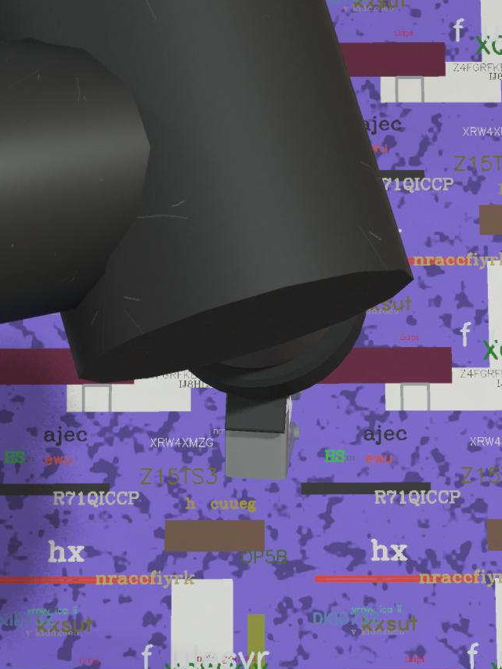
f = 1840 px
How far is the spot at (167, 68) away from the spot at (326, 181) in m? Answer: Around 0.038 meters
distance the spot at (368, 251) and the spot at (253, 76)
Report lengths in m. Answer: Around 0.041 meters
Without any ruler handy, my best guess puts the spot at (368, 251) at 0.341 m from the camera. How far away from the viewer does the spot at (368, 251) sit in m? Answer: Around 0.362 meters
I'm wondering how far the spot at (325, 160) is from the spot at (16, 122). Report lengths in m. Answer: Around 0.061 meters
